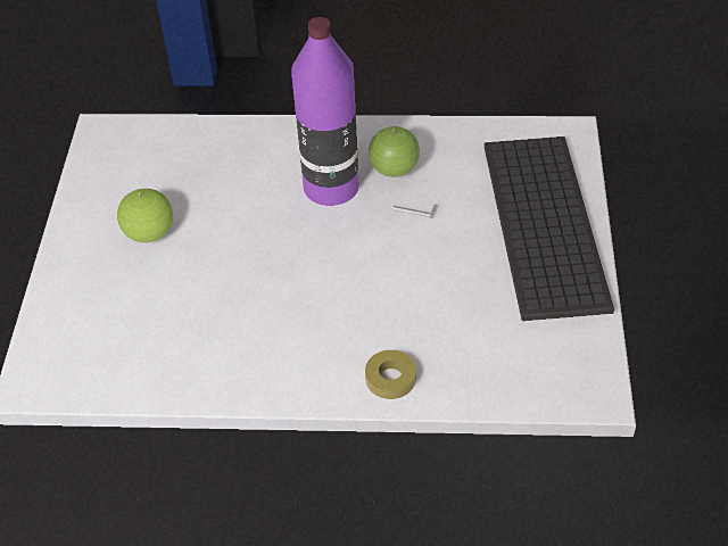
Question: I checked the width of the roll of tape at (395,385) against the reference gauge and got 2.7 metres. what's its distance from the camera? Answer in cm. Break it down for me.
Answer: 2.7 metres can't be right, so I'll go by the picture.
Actual size ≈ 6.7 cm
Edge pixels: (365, 374), (415, 374)
Size in pixels = 415 − 365 = 50 px
Focal length ≈ 1160 px
Distance from the camera = focal length × actual size / size in pixels = 1160 × 6.7 / 50 = 155.4 cm
